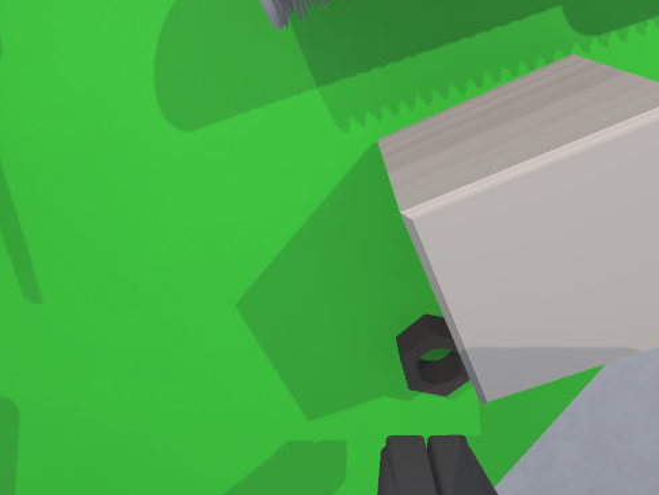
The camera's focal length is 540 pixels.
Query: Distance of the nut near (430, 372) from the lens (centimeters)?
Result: Roughly 12.7 cm.
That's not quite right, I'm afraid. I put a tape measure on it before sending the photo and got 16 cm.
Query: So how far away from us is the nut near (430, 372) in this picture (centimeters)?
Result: 16 cm.
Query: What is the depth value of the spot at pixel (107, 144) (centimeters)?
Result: Roughly 13.3 cm.
